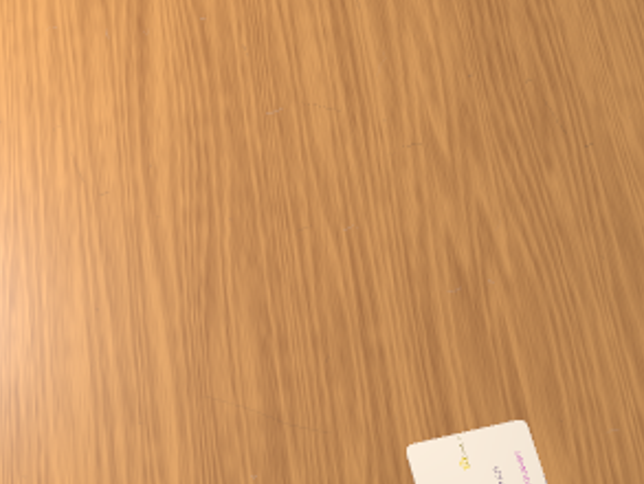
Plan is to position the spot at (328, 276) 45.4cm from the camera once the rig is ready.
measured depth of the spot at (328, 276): 39.8cm
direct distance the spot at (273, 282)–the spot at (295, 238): 2.4cm
